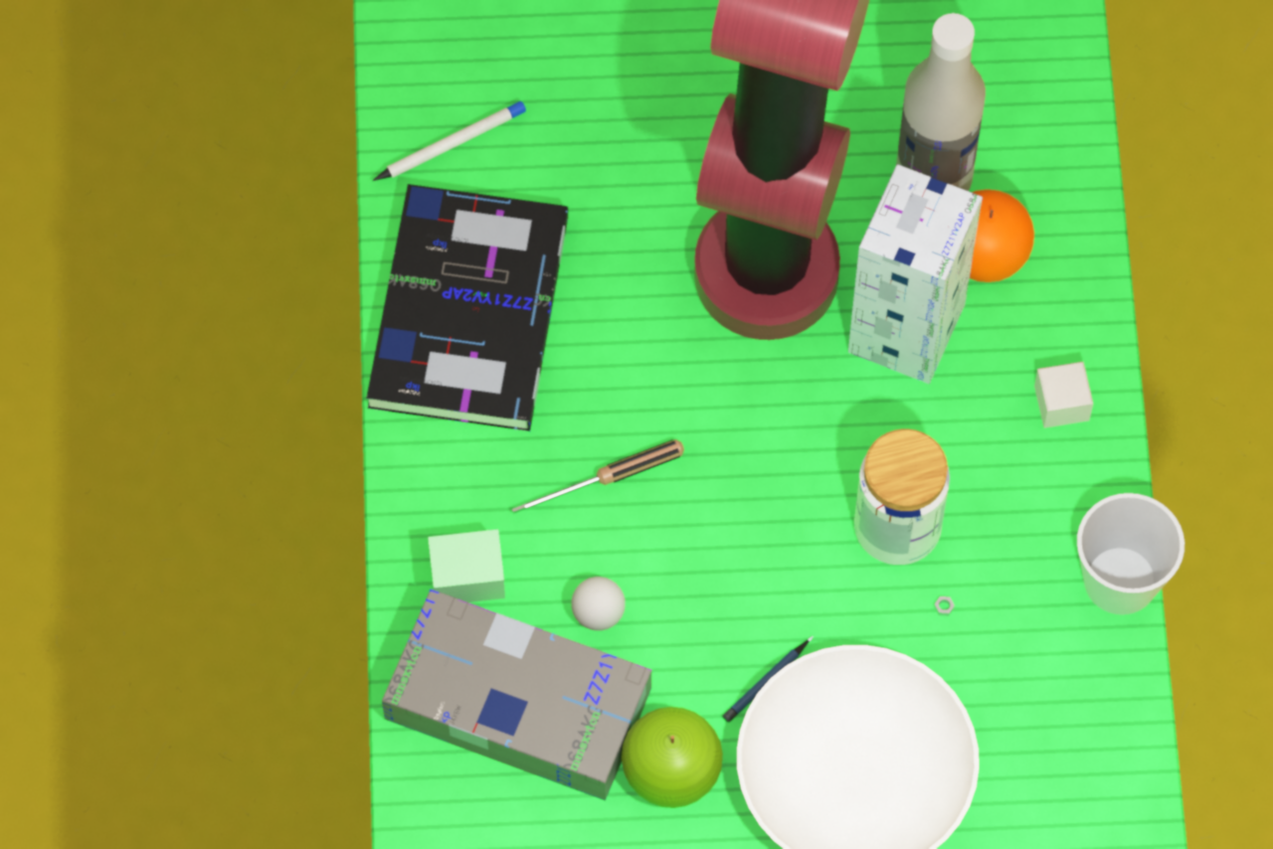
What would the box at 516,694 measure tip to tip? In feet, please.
approximately 0.6 ft

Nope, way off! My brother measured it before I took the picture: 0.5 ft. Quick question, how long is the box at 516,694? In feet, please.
0.5 ft

